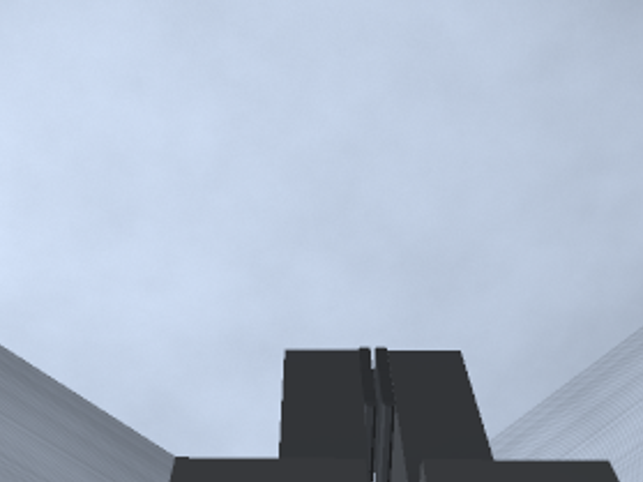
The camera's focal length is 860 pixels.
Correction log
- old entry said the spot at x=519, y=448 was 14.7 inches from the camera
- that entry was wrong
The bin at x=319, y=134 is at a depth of 12.6 inches.
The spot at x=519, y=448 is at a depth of 15.2 inches.
